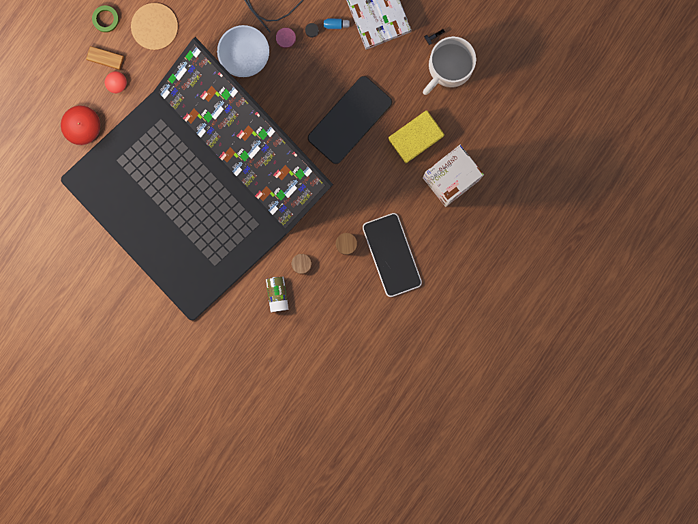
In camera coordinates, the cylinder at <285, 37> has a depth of 17.6 feet.
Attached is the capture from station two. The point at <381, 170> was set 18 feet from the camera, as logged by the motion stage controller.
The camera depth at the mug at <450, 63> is 18 feet.
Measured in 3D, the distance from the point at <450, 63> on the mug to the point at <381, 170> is 0.8 feet.
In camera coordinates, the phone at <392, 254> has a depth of 18 feet.
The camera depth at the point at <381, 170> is 18 feet.
